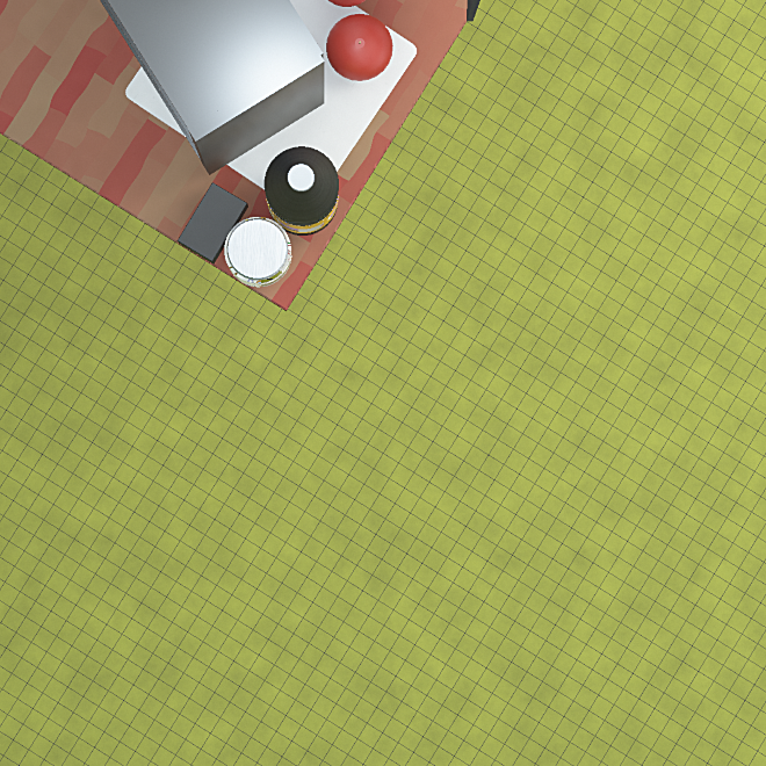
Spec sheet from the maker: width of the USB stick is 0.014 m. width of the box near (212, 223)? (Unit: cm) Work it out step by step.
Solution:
Distance ≈ 357.8 cm
Edge pixels: (195, 212), (229, 233)
Apparent size = sqrt((229 - 195)^2 + (233 - 212)^2) = 40 px
Focal length ≈ 2900 px
True size = distance * apparent size / focal length = 357.8 * 40 / 2900 = 4.9 cm
